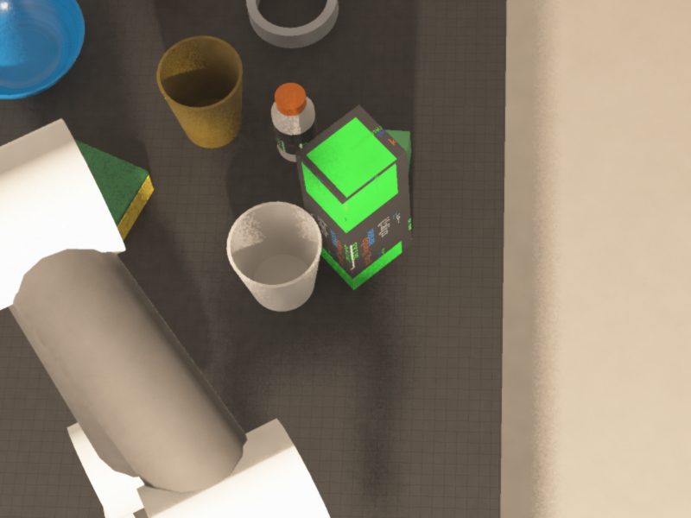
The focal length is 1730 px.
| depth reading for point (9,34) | 183 cm |
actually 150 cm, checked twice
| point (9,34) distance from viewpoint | 150 cm |
